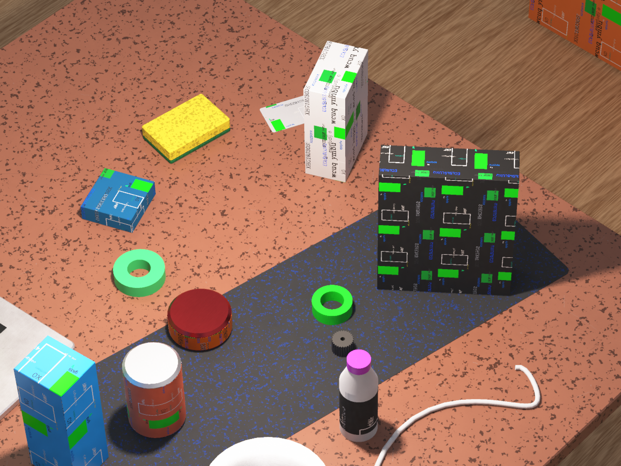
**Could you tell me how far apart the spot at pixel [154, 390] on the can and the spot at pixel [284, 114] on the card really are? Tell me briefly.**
0.62 m

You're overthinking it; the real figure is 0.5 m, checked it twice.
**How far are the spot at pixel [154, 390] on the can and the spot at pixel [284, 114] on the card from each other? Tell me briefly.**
I'll go with the given 0.5 m.

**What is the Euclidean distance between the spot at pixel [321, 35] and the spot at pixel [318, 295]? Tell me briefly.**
1.18 m

